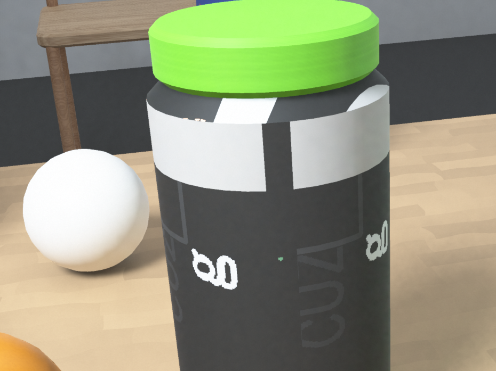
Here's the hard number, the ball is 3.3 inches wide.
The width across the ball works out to 3.3 inches.
